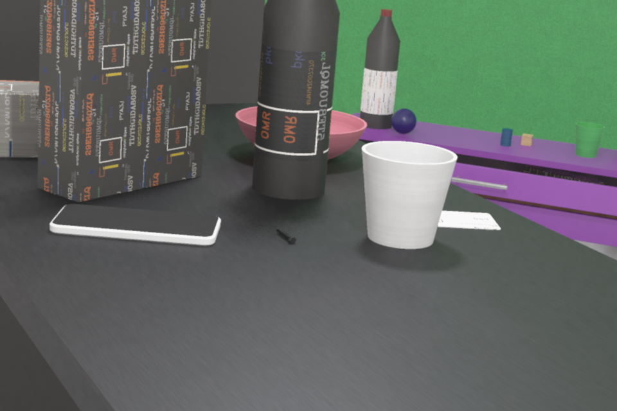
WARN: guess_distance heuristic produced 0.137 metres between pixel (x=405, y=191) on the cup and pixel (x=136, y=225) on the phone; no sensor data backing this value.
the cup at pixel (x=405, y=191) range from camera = 1.03 metres
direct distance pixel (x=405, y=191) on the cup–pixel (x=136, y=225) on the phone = 0.239 metres
